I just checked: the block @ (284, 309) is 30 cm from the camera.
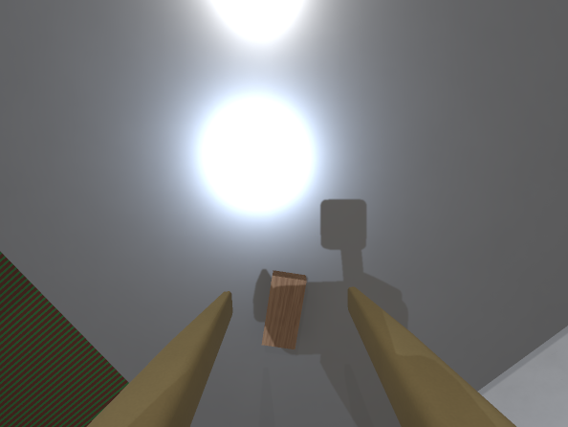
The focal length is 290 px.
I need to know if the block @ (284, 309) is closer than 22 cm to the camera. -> No
